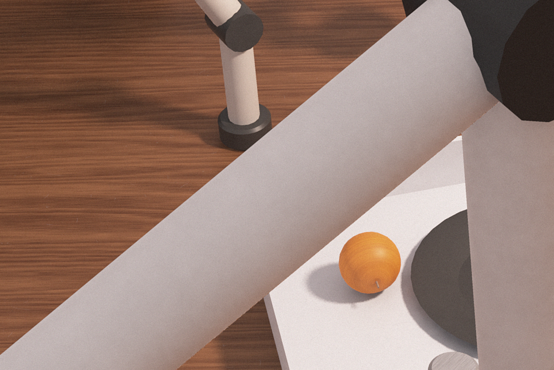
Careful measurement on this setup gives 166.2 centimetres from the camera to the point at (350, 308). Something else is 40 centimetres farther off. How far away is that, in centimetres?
206.2 centimetres

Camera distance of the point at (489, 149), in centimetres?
86.2 centimetres

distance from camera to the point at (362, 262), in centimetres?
163.5 centimetres

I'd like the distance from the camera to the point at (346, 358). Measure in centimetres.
160.6 centimetres

